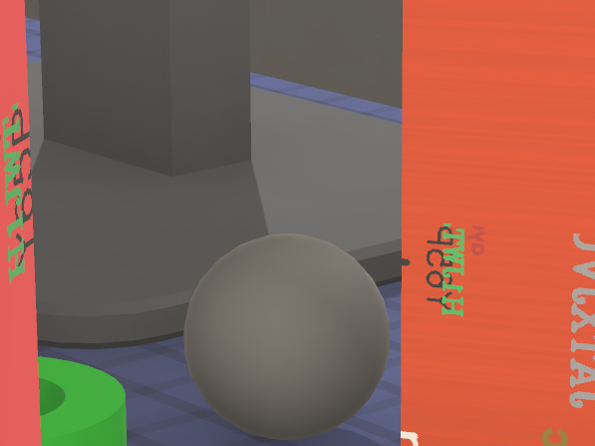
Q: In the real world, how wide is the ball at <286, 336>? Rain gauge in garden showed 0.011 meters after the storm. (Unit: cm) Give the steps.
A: Distance ≈ 57.8 cm
Opposite edges: (184, 336), (389, 336)
Size in the image = 389 − 184 = 205 px
Focal length ≈ 3030 px
Real size = distance × size in the image ÷ focal length = 57.8 × 205 ÷ 3030 = 3.9 cm
